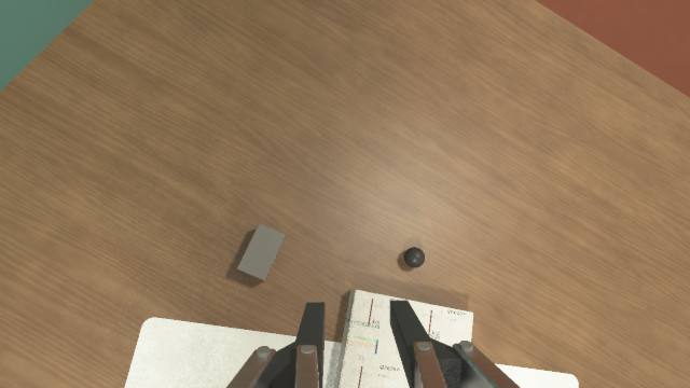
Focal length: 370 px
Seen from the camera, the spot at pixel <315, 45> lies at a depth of 52.6 cm.
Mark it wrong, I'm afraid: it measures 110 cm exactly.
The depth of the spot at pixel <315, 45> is 110 cm.
